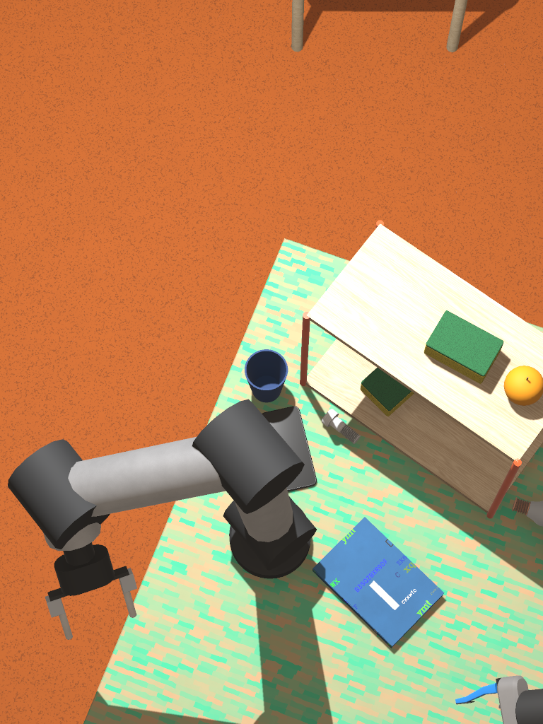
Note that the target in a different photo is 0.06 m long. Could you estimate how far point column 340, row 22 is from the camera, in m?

3.85

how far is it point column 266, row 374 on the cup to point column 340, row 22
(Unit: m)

1.39

